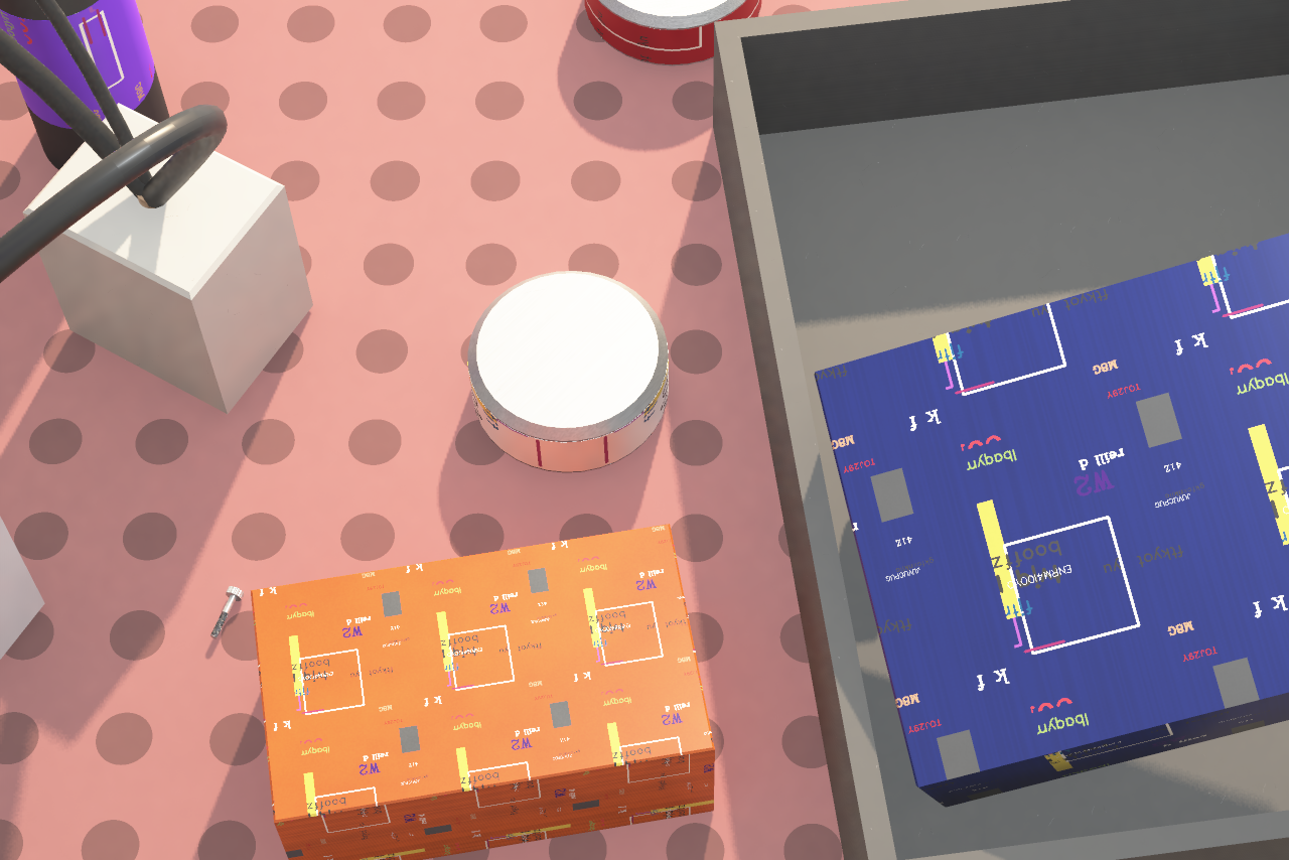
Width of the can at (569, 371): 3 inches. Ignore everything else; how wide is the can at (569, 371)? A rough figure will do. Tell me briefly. The physical width of the can at (569, 371) comes out to 3 inches.
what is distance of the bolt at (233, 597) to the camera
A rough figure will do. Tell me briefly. Measured from the camera, the bolt at (233, 597) is 37 inches away.
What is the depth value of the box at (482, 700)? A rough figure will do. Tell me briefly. Relative to the camera, the box at (482, 700) sits at a depth of 33 inches.
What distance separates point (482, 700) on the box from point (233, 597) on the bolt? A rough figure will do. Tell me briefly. From point (482, 700) on the box to point (233, 597) on the bolt it is 5 inches.
